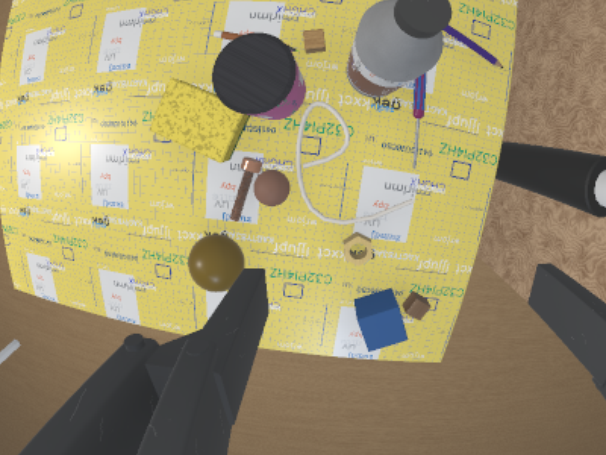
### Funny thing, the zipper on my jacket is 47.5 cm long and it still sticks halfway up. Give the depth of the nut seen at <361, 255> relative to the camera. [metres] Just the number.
0.383

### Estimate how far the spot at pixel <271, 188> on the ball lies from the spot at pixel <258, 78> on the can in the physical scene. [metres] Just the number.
0.129

